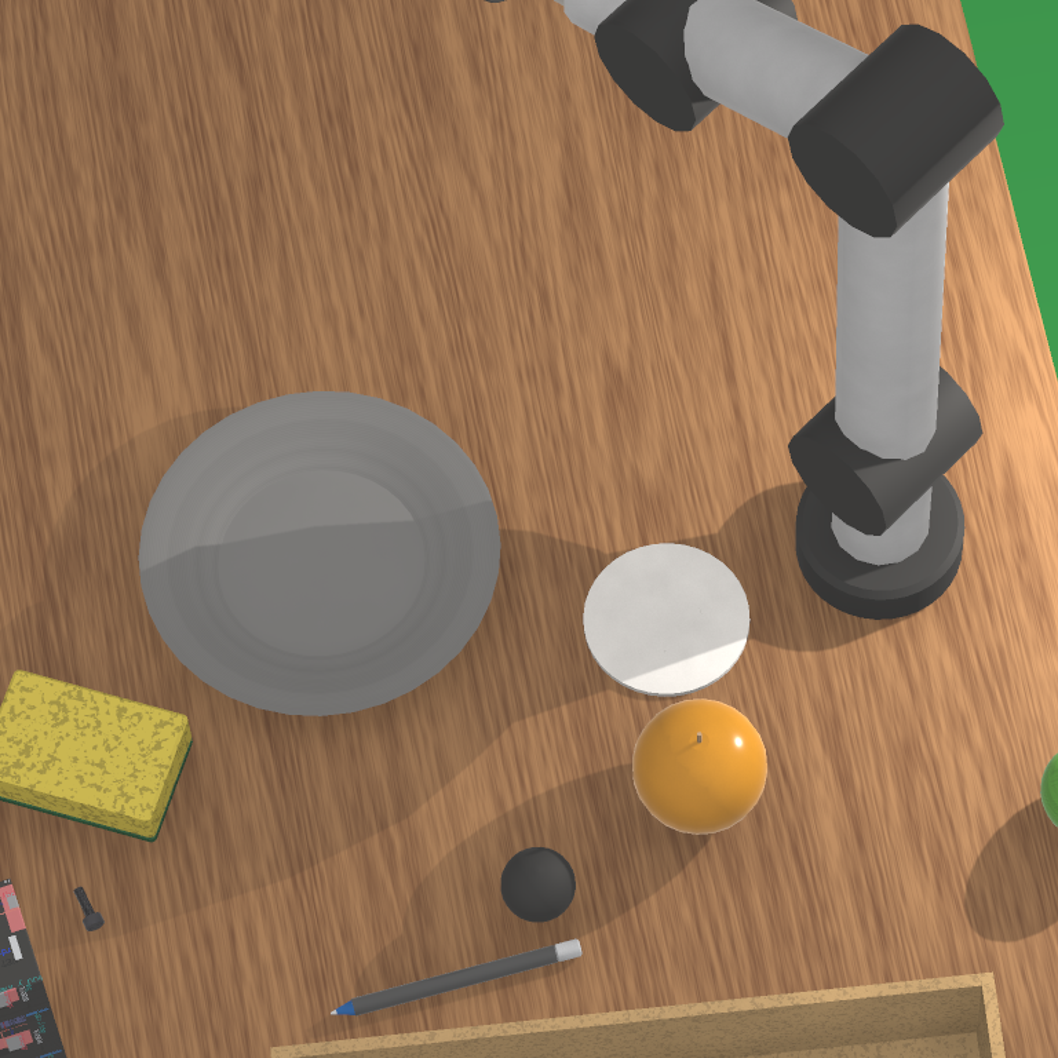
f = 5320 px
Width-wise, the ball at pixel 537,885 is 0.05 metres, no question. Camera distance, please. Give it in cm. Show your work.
Actual span: about 5.0 cm (from the question)
Edge pixels: (500, 885), (575, 885)
Span in pixels = 575 - 500 = 75 px
Depth = focal length * actual span / span in pixels = 5320 * 5.0 / 75 = 354.7 cm
